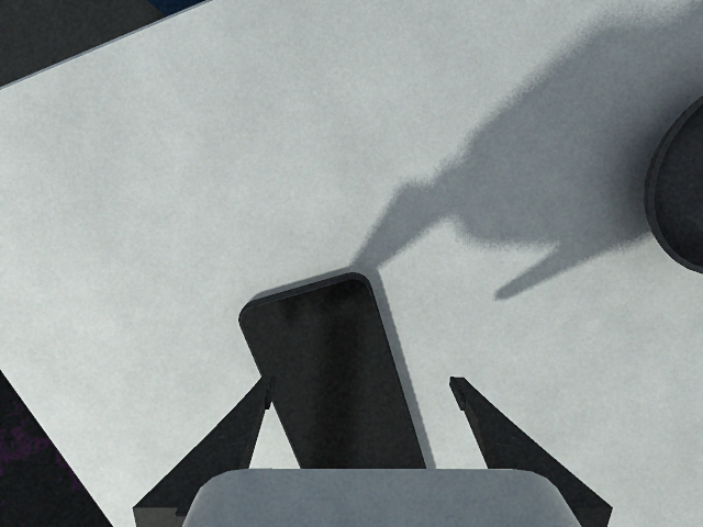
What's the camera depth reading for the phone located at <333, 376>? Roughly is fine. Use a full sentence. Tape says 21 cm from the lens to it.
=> Along the camera's viewing axis, the phone located at <333, 376> is 21 cm out.
